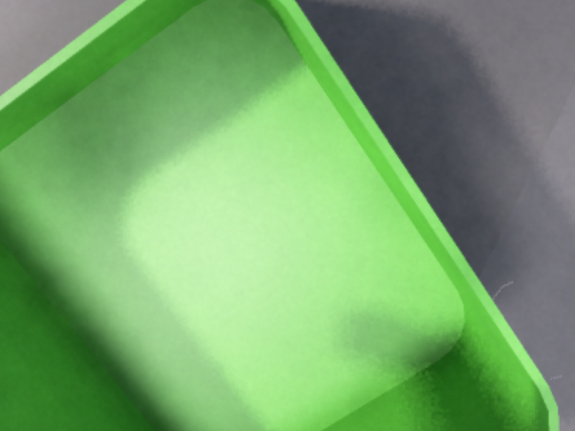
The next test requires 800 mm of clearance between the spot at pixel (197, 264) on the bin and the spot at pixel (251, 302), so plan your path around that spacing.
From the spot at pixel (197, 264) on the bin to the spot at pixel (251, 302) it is 25 mm.
